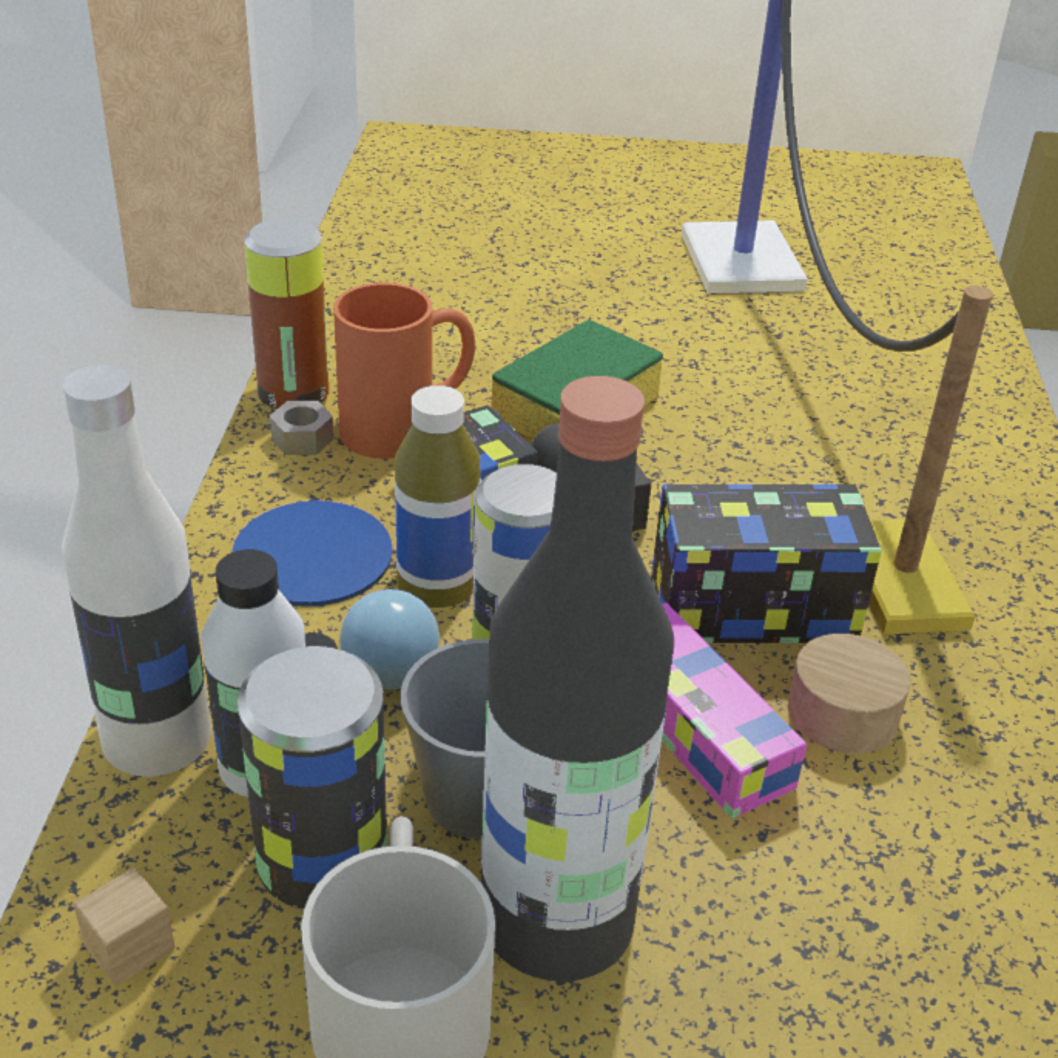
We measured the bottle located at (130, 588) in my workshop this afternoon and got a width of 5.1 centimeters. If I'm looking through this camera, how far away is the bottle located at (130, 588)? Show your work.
True size = 5.1 cm (given)
Edge pixels: (68, 580), (186, 560)
Size in the image = √((186 - 68)² + (580 - 560)²) = 120 px
Focal length ≈ 1420 px
Depth = focal length × true size / size in the image = 1420 × 5.1 / 120 = 60.3 cm
